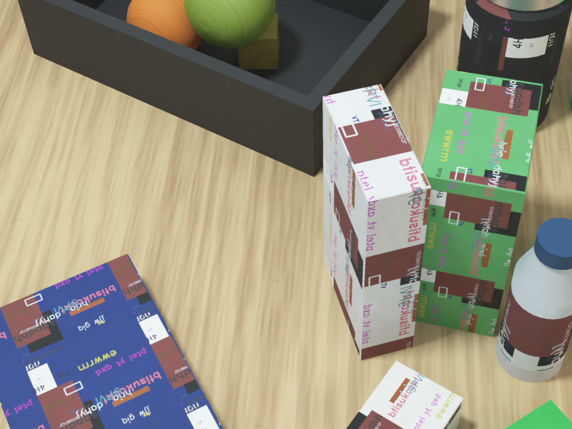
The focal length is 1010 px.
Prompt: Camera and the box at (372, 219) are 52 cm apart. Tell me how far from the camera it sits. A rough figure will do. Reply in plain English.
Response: Measured from the camera, the box at (372, 219) is 52 cm away.

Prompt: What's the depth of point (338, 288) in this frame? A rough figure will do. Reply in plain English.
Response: The depth of point (338, 288) is 65 cm.

